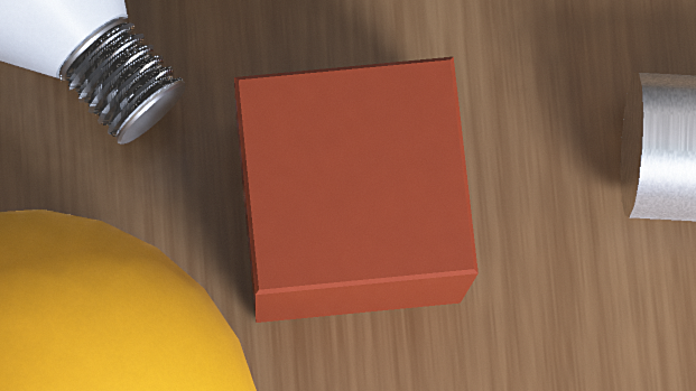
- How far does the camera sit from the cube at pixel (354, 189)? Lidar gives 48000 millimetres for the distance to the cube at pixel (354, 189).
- It looks closer to 398 millimetres, so I'd double-check that 48000 millimetres.
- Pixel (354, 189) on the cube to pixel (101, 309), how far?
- Around 56 millimetres.
